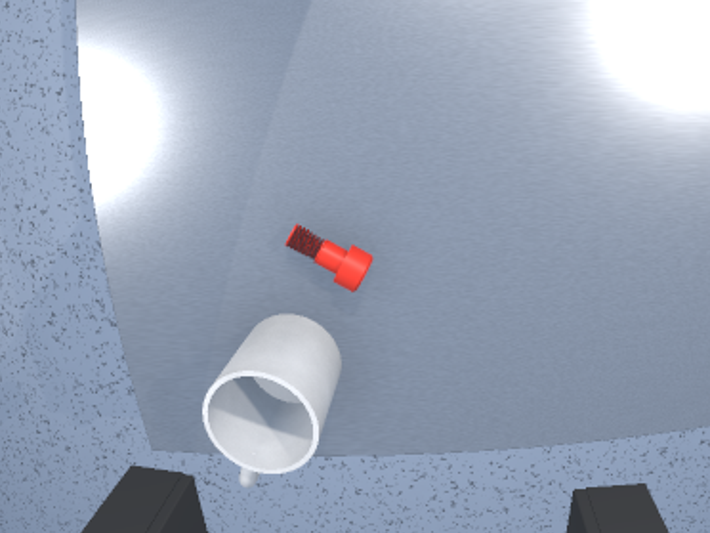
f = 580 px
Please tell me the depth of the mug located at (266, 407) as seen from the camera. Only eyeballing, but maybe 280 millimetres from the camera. 372 millimetres
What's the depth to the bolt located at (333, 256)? 336 millimetres
